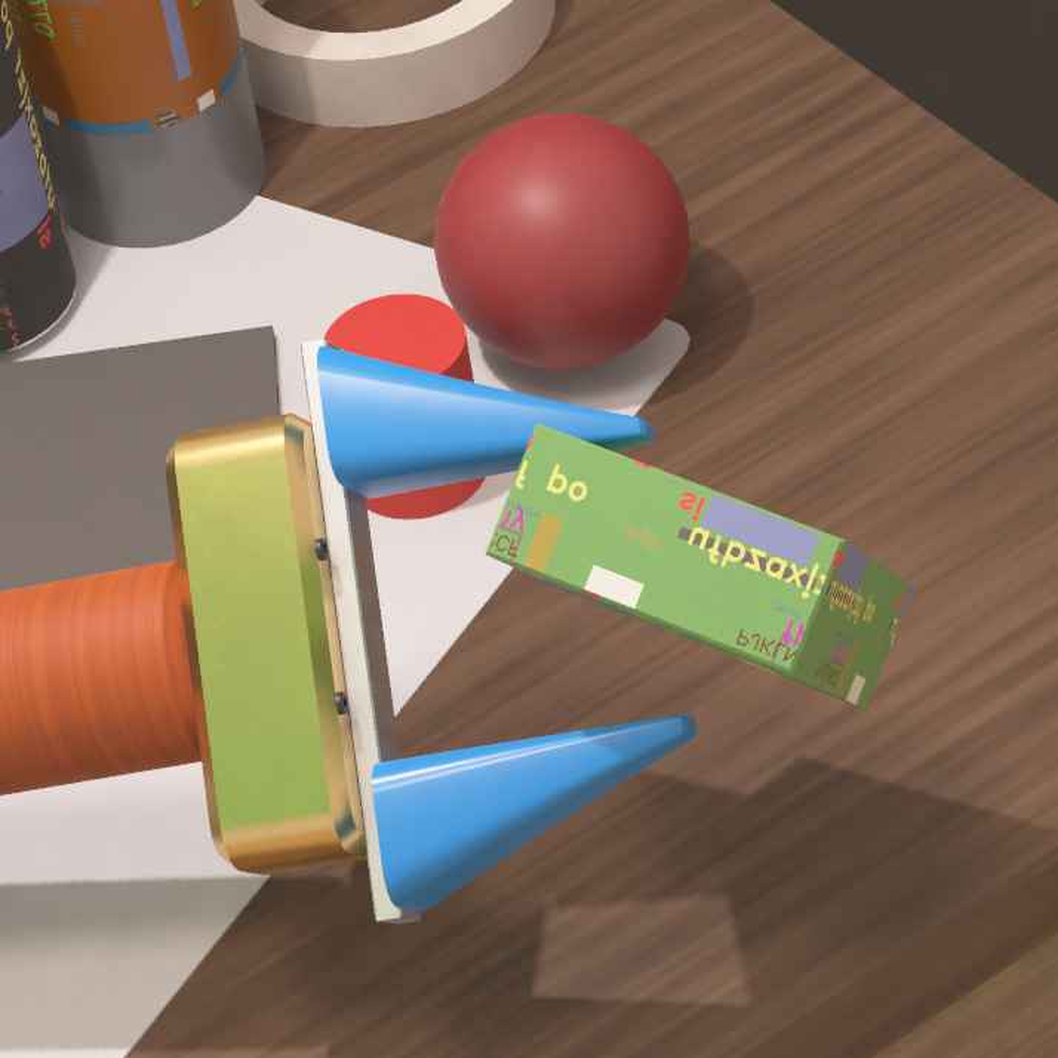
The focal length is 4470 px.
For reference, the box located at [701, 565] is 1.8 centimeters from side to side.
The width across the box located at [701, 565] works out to 1.8 centimeters.
